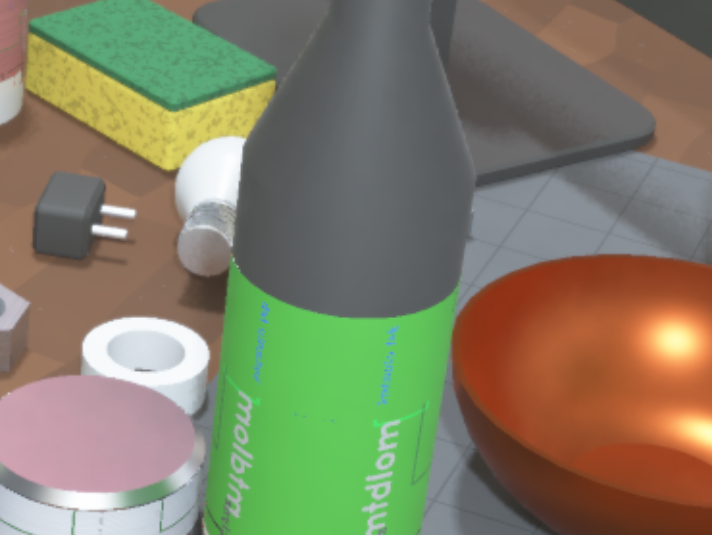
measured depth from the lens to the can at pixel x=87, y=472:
86.7 centimeters
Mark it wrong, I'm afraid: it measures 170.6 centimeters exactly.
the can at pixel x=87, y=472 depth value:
170.6 centimeters
